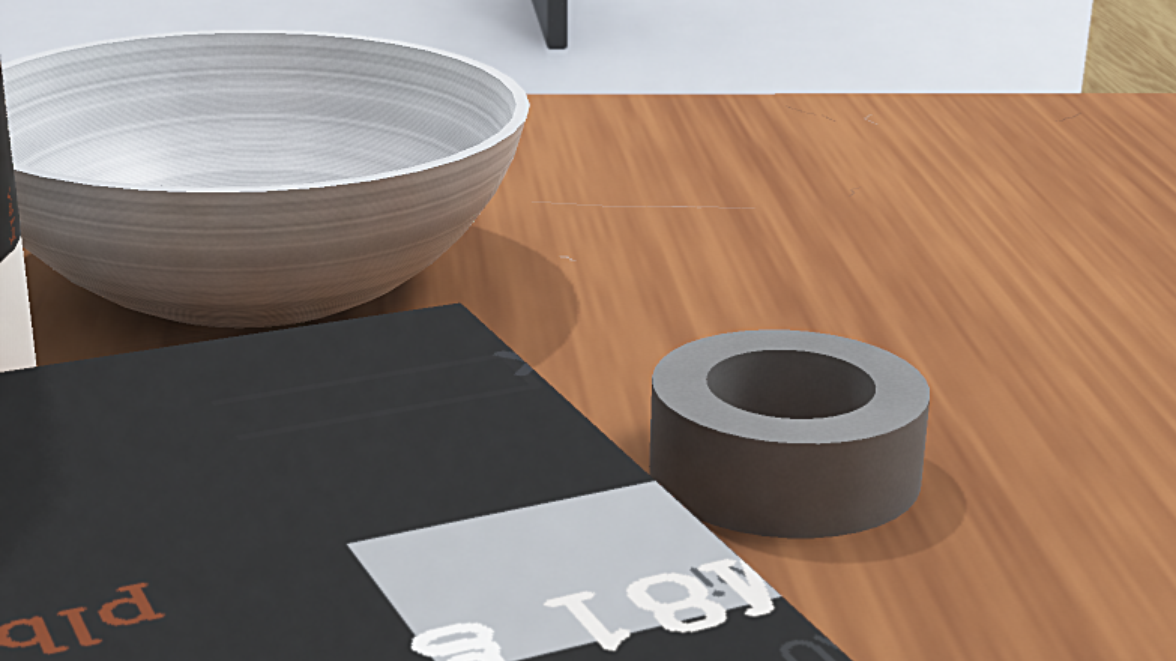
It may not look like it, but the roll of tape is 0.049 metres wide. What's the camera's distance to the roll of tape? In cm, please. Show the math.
Physical size ≈ 4.9 cm (your figure)
Edges: (651, 428), (924, 440)
Size in pixels = √((924 − 651)² + (440 − 428)²) = 273 px
Focal length ≈ 1950 px
Distance = focal length × physical size / size in pixels = 1950 × 4.9 / 273 = 35.0 cm
